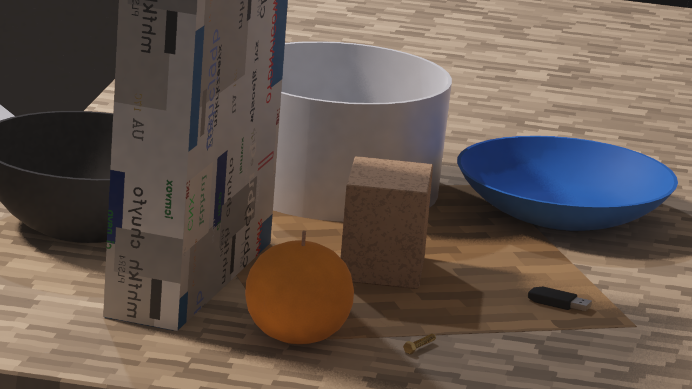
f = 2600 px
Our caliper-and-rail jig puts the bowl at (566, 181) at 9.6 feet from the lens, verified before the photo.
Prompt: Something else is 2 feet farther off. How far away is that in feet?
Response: 11.6 feet

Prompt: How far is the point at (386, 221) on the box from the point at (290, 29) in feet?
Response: Approx. 3.1 feet

